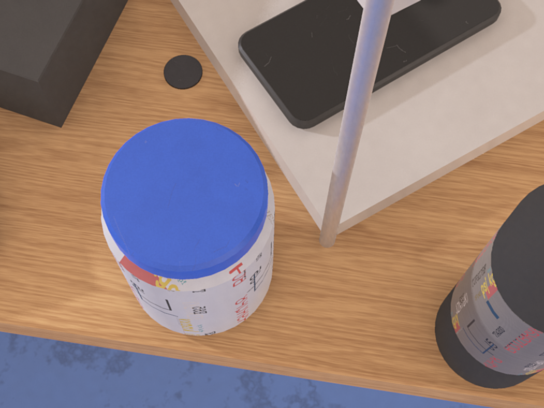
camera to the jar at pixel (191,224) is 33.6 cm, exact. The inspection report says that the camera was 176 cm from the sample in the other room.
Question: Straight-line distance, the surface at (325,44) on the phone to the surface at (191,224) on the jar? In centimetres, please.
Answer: approximately 18.5 cm

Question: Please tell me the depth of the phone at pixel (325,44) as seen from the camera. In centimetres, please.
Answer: approximately 47.3 cm

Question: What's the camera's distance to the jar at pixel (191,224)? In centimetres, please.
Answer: 33.6 cm

